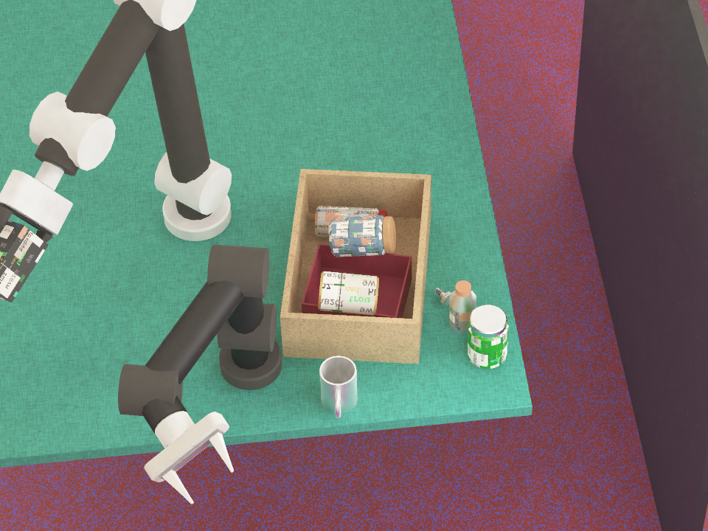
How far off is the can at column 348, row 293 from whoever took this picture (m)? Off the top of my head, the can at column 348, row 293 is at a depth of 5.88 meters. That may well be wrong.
3.93
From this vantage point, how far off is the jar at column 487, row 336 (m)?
3.9
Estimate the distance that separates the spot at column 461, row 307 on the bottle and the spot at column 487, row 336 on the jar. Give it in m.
0.1
